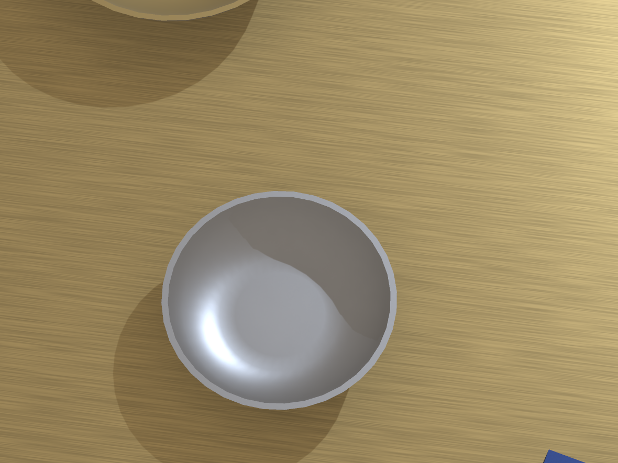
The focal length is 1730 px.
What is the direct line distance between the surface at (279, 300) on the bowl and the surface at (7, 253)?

Just about 136 mm.

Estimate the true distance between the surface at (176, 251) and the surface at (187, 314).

30 mm

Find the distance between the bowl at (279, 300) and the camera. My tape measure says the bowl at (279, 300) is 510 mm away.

510 mm, as you mentioned.

